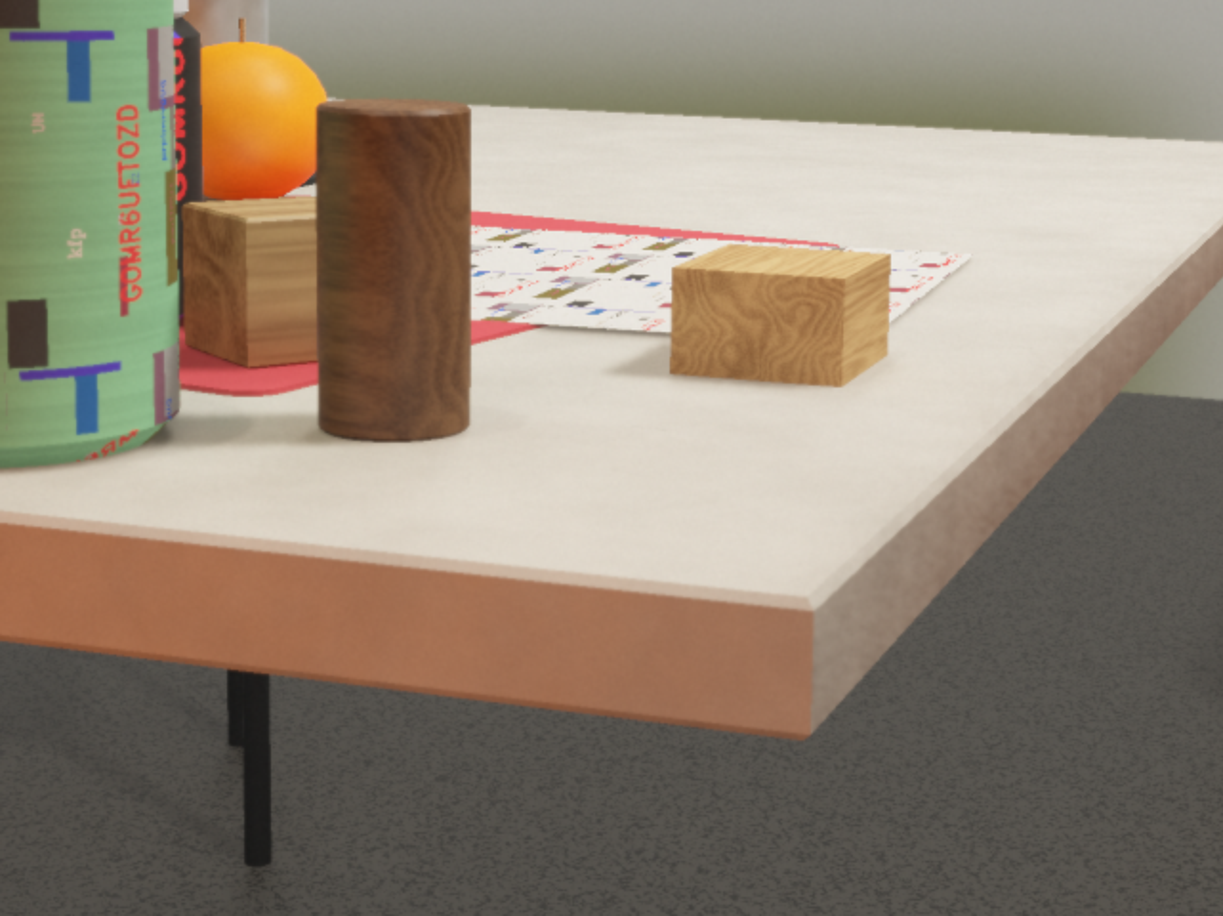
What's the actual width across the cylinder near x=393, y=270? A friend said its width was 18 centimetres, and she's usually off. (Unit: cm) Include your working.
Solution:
Distance from the camera ~ 58.9 cm
Opposite edges: (317, 270), (470, 270)
Size in pixels = 470 - 317 = 153 px
Focal length ~ 2460 px
Real size = distance from the camera * size in pixels / focal length = 58.9 * 153 / 2460 = 3.7 cm
